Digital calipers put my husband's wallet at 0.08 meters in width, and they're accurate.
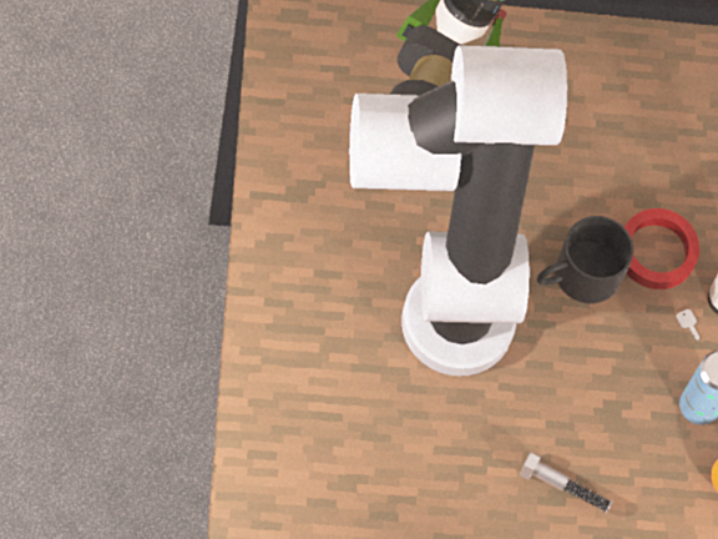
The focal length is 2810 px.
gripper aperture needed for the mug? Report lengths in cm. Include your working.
Depth ≈ 360.6 cm
Endpoints: (563, 245), (624, 276)
Size in the image = sqrt((624 - 563)^2 + (276 - 245)^2) = 68 px
Actual size = depth * size in the image / focal length = 360.6 * 68 / 2810 = 8.7 cm
